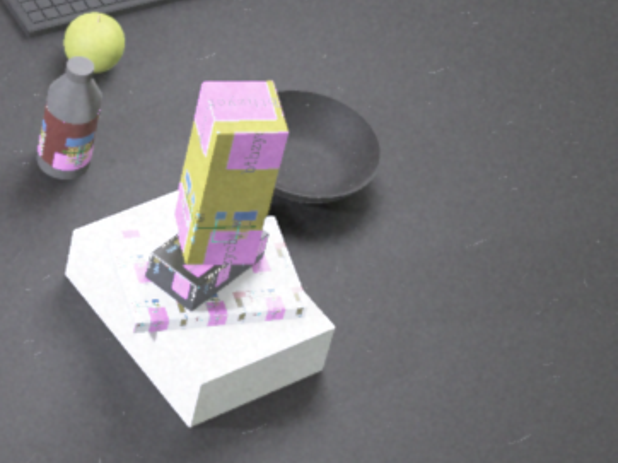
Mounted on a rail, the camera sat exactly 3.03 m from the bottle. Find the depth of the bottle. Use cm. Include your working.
Distance = 303.0 cm (your figure)
Answer: 303.0 cm
